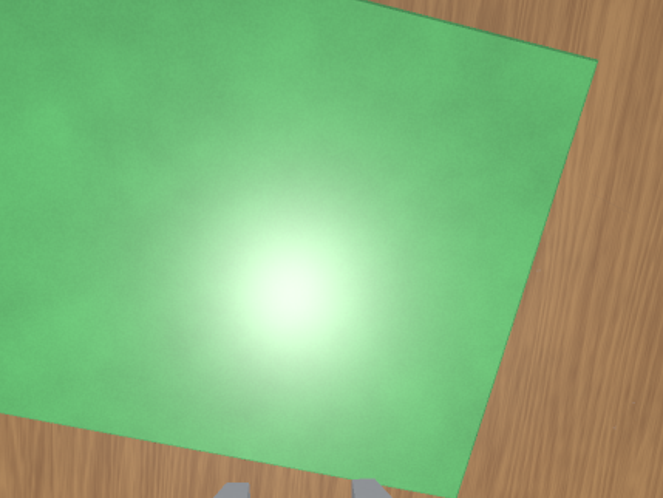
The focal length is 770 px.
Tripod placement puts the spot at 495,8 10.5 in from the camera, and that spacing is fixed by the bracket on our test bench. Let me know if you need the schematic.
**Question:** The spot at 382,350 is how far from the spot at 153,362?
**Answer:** 2.5 in

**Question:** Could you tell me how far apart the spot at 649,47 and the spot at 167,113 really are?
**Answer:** 7 in

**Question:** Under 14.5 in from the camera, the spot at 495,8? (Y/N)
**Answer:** Y

